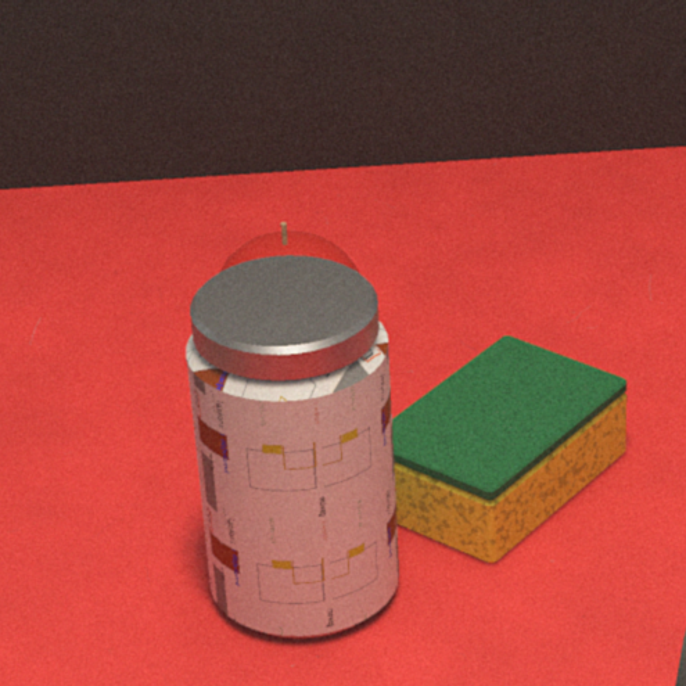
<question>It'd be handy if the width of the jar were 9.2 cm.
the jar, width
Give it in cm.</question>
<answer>7.3</answer>
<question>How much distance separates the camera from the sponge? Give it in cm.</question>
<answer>97.8</answer>
